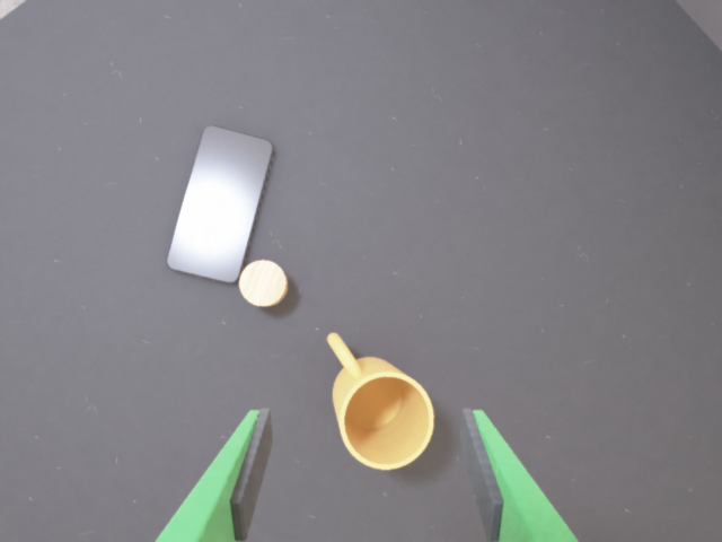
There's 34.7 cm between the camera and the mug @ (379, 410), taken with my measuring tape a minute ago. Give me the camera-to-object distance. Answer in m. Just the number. 0.347
